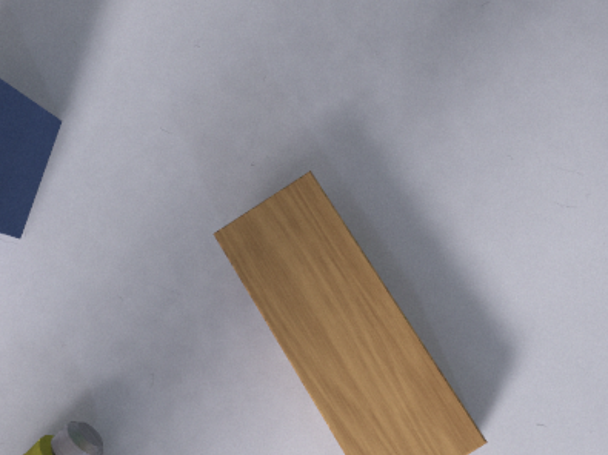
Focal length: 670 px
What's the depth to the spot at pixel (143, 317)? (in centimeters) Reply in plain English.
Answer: Depth: 28.3 centimeters.
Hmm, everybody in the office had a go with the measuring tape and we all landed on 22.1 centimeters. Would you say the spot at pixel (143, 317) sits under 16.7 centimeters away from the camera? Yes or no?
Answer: no
